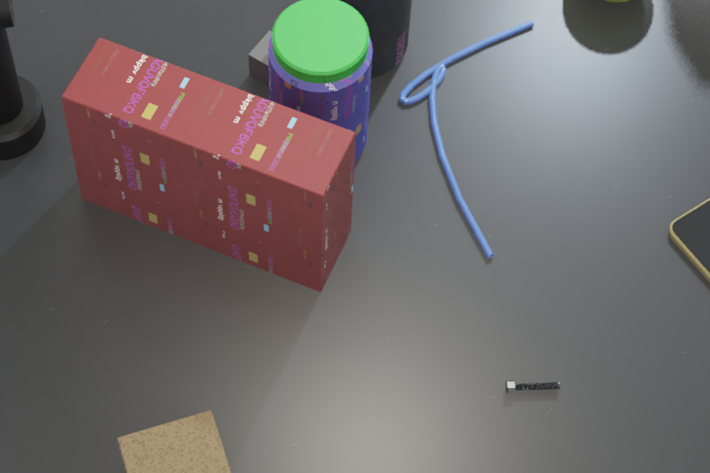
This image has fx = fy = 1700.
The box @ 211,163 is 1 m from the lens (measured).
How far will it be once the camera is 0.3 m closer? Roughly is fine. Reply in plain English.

That comes to 0.7 m.

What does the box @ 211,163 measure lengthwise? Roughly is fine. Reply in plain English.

The span of the box @ 211,163 along its longest direction is 0.2 m.

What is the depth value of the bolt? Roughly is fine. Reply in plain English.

Relative to the camera, the bolt sits at a depth of 1 m.

